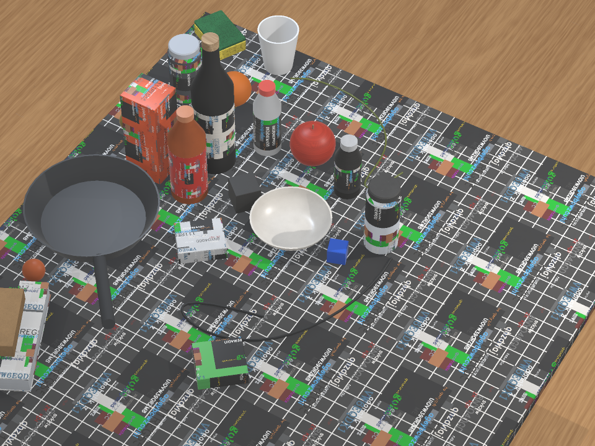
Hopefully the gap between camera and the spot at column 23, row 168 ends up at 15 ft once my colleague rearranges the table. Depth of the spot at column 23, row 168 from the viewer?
It's 14 ft away.
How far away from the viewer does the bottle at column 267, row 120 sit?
It's 10.2 ft away.
